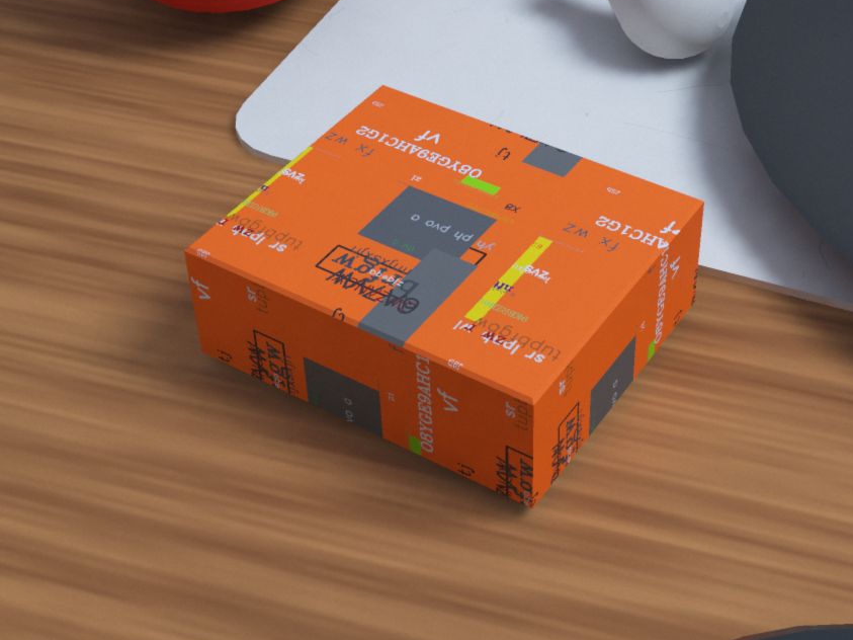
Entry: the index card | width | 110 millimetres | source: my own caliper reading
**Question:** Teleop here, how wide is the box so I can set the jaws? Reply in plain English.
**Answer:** The box measures 87 millimetres across.

